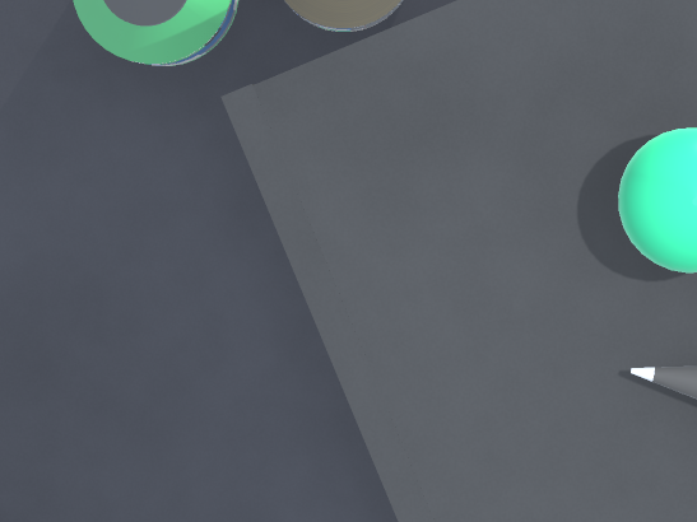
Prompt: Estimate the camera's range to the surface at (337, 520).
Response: 1.75 metres

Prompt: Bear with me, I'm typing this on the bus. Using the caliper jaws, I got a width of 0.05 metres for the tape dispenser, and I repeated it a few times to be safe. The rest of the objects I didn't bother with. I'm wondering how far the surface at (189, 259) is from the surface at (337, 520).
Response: 0.11 metres

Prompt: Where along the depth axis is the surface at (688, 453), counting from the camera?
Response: 1.34 metres

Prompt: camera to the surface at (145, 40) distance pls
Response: 1.62 metres

